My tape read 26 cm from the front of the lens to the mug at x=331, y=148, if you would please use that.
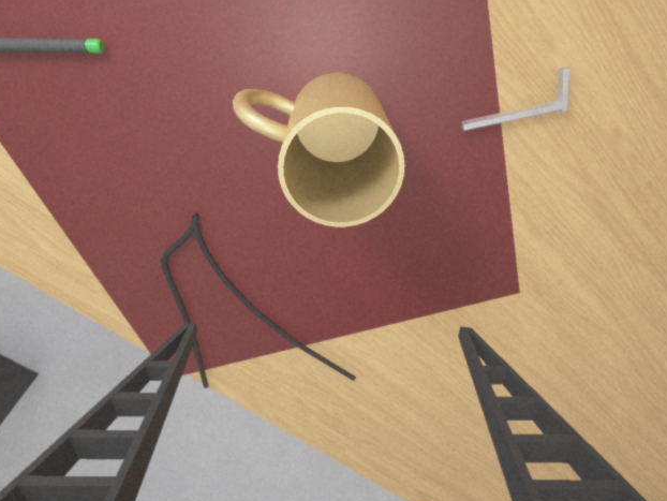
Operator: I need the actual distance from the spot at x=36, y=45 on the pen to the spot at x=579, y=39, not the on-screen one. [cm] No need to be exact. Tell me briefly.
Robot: It comes to 29 cm.
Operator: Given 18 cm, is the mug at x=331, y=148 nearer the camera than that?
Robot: nope
